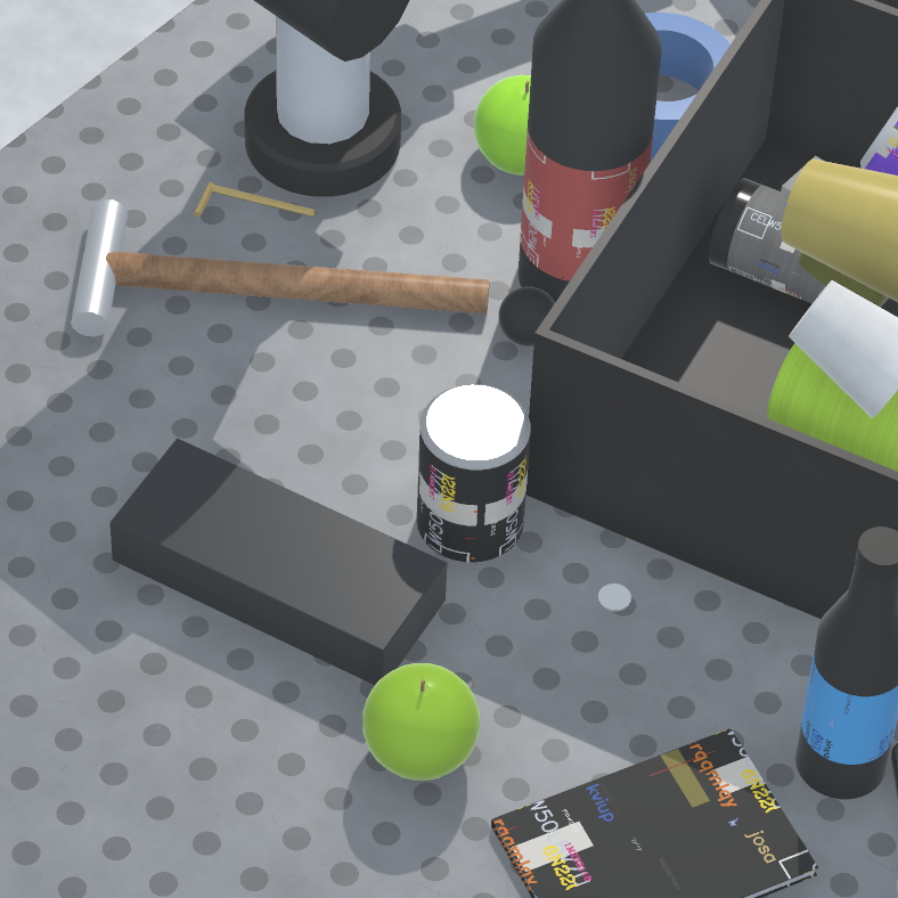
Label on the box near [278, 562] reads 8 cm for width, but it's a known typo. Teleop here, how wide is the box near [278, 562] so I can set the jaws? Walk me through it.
Distance from the camera ≈ 251.2 cm
Edge pixels: (247, 623), (307, 498)
Size in the image = √((307 − 247)² + (623 − 498)²) = 139 px
Focal length ≈ 3720 px
Actual size = distance from the camera × size in the image / focal length = 251.2 × 139 / 3720 = 9.4 cm
